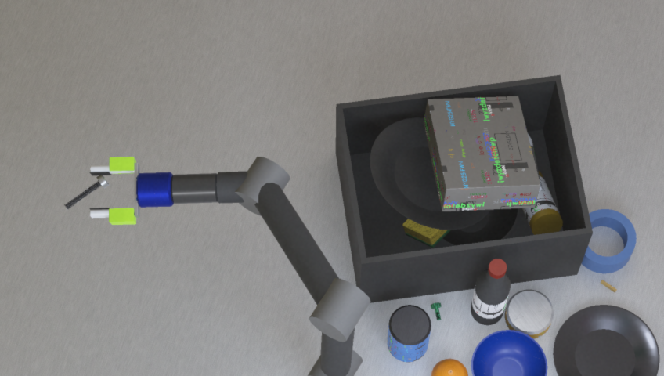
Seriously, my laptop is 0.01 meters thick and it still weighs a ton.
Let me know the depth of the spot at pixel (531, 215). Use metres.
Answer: ~3.39 meters
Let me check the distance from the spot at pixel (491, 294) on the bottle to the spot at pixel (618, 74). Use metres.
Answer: ~0.58 meters
